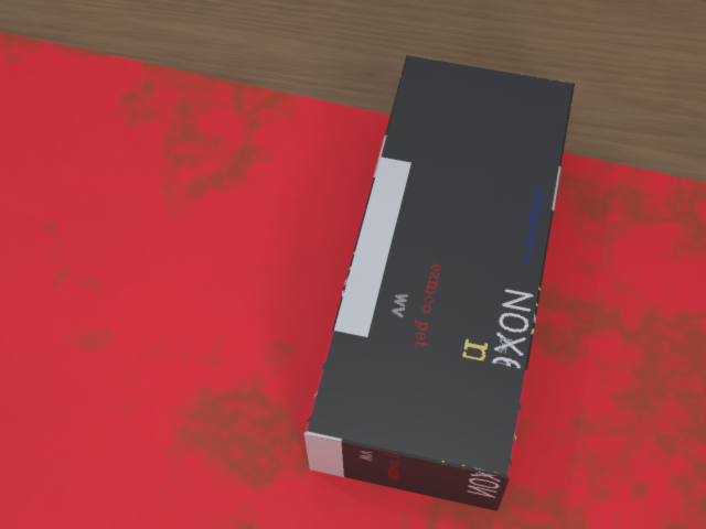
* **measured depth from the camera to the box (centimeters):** 36.5
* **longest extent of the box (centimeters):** 16.8
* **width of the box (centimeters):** 6.7
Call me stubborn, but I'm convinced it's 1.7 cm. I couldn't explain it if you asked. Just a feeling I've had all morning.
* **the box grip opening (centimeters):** 6.7
